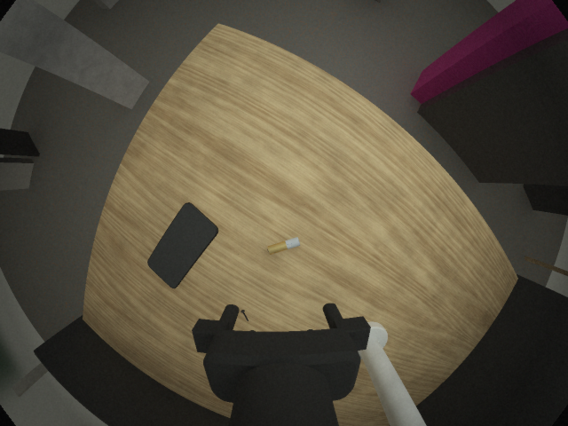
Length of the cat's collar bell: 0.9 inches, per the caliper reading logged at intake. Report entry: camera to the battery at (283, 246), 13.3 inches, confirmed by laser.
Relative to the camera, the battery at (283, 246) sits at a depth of 13.3 inches.
